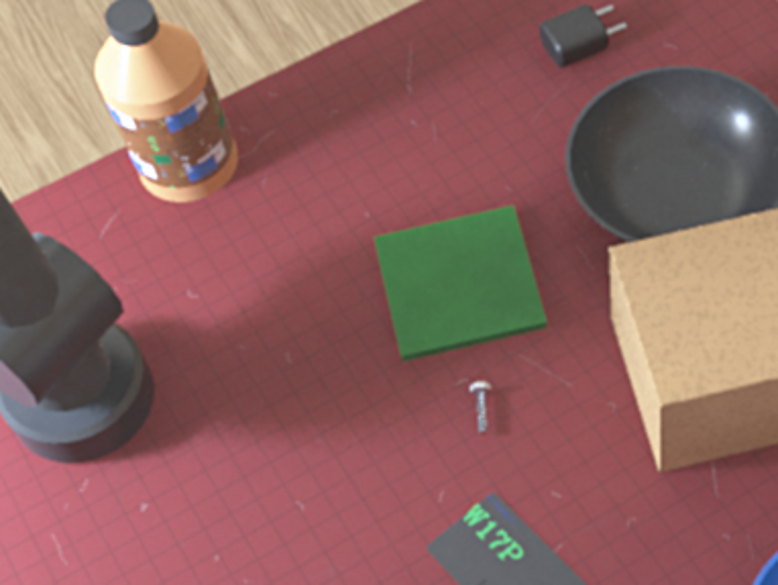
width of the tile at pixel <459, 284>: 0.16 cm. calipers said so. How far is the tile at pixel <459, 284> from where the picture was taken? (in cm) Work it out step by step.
0.16 cm can't be right, so I'll go by the picture.
True size ≈ 9.3 cm
Opposite edges: (389, 299), (530, 266)
Size in pixels = √((530 − 389)² + (299 − 266)²) = 145 px
Focal length ≈ 1650 px
Depth = focal length × true size ÷ size in pixels = 1650 × 9.3 ÷ 145 = 105.8 cm
